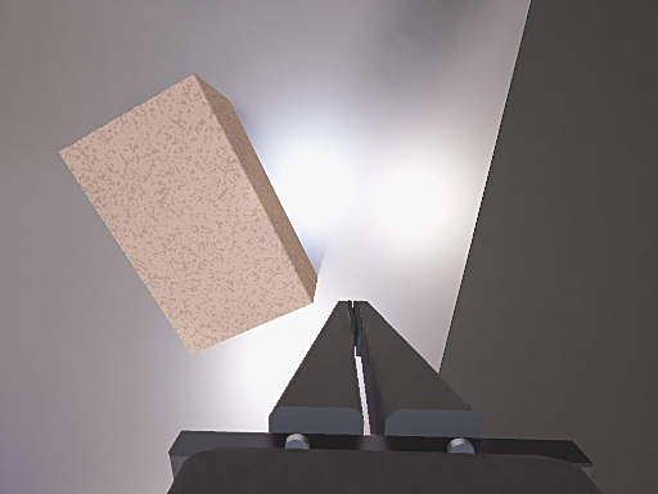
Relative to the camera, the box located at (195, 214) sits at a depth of 16.8 centimeters.
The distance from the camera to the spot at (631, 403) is 110.2 centimeters.
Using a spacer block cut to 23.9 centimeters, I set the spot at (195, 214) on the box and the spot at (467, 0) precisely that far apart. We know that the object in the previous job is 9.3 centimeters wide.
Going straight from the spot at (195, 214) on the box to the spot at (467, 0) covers 23.9 centimeters.
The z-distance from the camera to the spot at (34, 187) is 22.8 centimeters.
